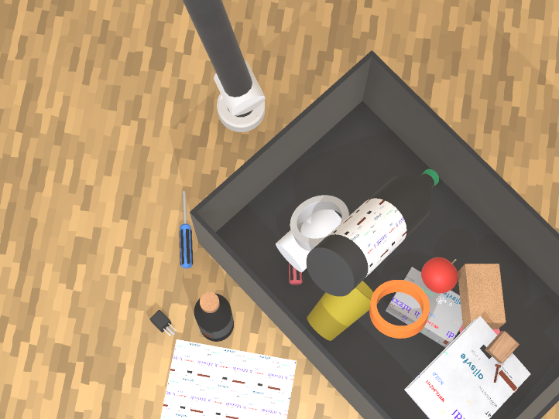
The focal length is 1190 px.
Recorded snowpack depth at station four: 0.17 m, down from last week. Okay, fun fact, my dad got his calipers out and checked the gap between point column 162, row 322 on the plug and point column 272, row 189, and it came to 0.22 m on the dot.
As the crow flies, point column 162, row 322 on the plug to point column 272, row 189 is 0.22 m.
